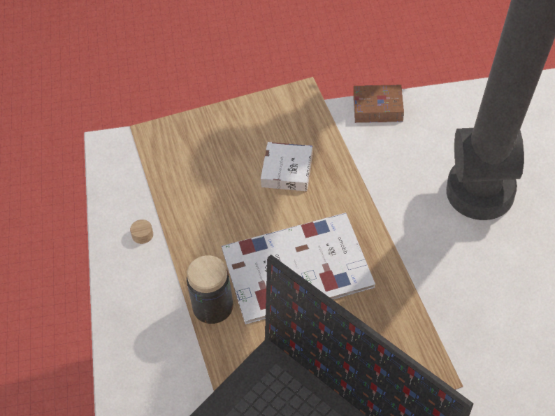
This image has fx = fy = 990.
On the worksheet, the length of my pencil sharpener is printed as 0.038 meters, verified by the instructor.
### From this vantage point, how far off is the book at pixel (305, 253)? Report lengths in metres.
About 1.6 meters

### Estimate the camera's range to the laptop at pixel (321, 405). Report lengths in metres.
About 1.5 meters

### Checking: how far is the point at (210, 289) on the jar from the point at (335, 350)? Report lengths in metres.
About 0.2 meters

